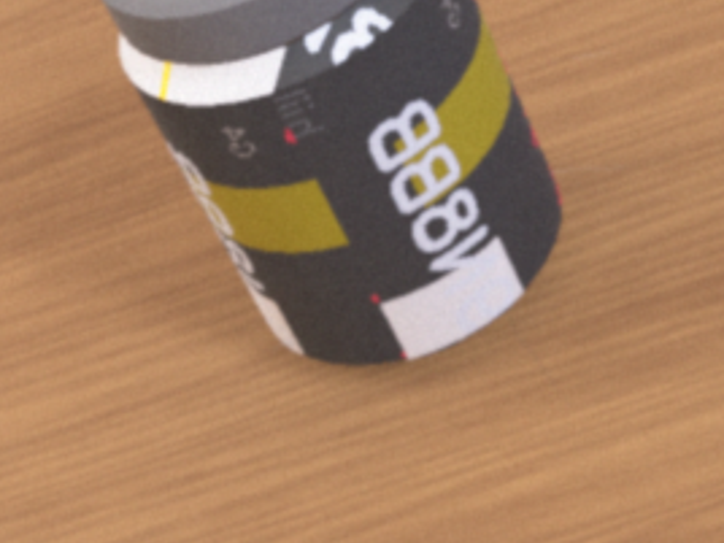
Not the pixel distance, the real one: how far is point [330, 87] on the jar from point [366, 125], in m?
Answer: 0.01 m
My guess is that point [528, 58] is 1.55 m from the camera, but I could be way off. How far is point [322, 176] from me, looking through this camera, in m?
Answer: 0.44 m
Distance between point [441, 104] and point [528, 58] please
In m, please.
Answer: 0.1 m
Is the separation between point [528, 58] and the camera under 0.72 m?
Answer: yes
